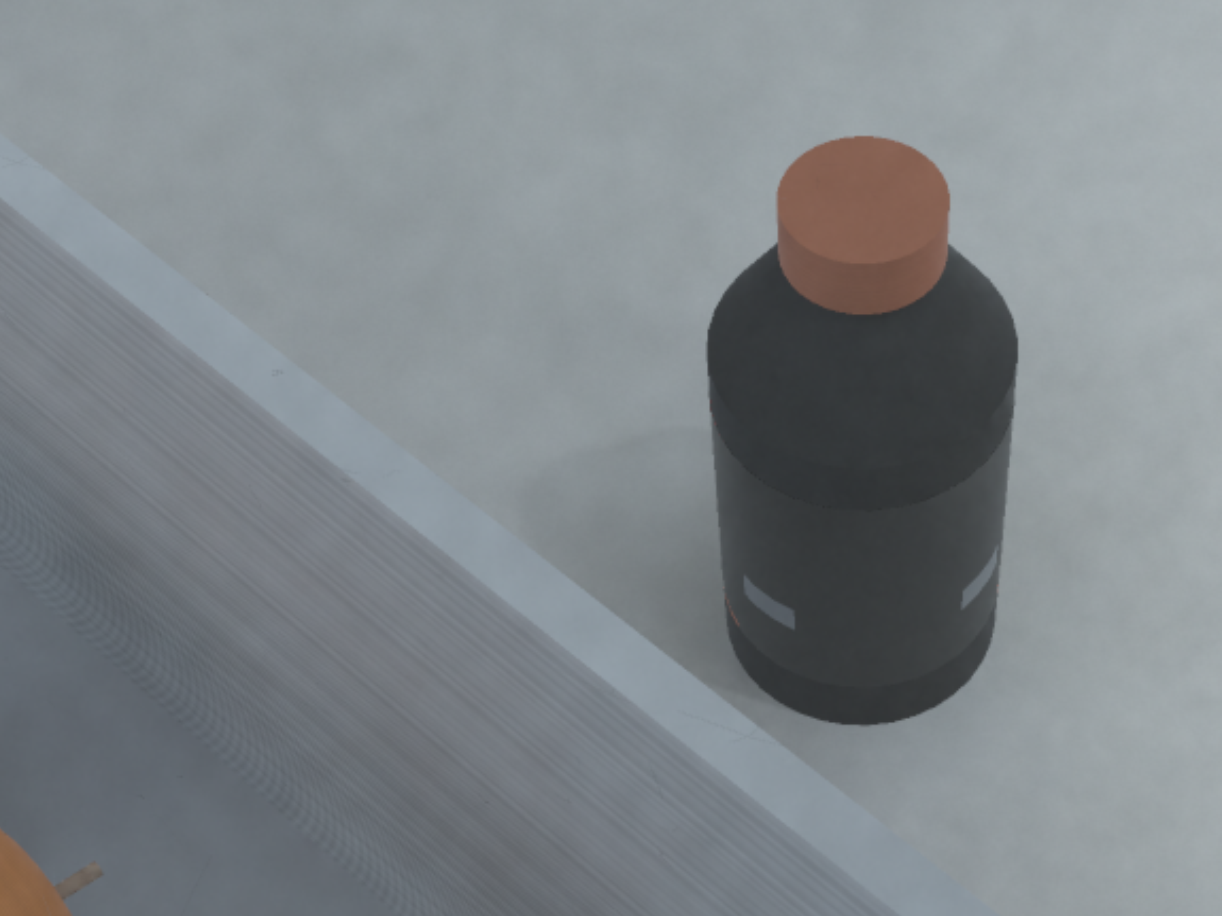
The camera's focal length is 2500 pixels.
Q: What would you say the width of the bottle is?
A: about 5.5 centimeters
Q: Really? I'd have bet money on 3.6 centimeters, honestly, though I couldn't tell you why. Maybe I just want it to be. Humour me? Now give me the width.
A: about 5.5 centimeters
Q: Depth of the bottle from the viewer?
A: about 44.7 centimeters
